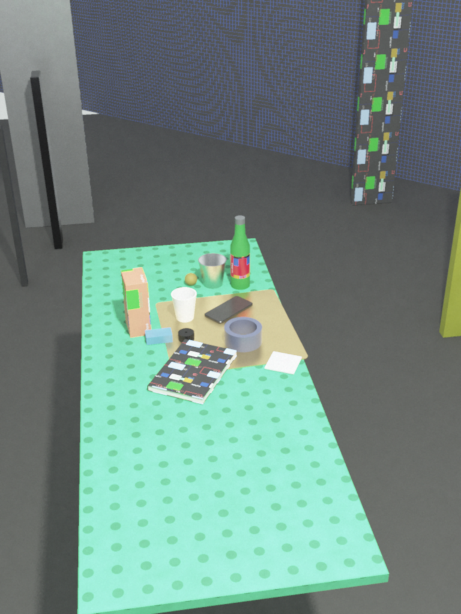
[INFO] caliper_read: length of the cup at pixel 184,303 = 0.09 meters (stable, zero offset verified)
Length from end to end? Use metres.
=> 0.09 meters
